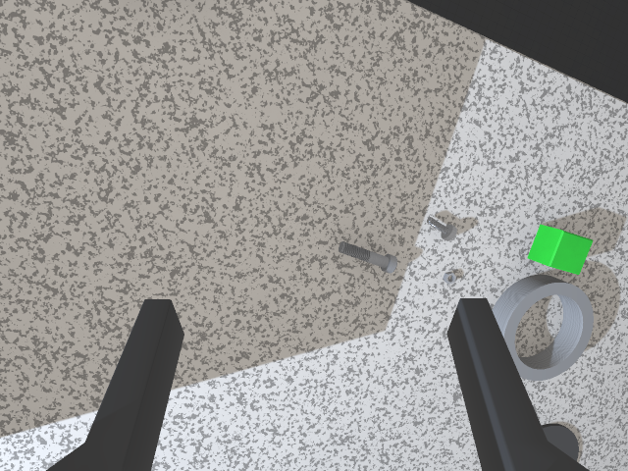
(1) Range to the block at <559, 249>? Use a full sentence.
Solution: The distance between the lens and the block at <559, 249> is 384 mm.
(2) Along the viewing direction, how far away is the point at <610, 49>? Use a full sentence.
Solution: Relative to the camera, the point at <610, 49> sits at a depth of 1229 mm.
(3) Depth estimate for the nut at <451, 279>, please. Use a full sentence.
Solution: The nut at <451, 279> has a depth from the camera of 396 mm.
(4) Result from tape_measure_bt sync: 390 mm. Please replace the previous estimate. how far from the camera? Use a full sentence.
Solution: Seen from the camera, the nut at <451, 279> lies at a depth of 390 mm.
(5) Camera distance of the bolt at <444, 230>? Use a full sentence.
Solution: The bolt at <444, 230> is at a depth of 369 mm.
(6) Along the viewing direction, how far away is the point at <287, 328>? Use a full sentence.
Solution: The camera sees the point at <287, 328> at a depth of 364 mm.
